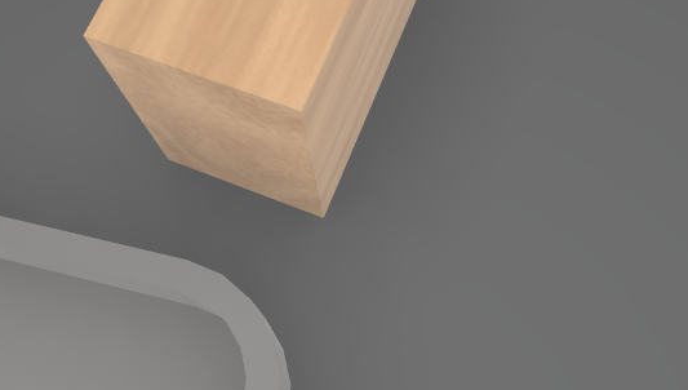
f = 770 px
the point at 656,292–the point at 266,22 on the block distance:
0.12 m
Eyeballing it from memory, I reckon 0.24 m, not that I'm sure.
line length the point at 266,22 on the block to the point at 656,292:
0.12 m
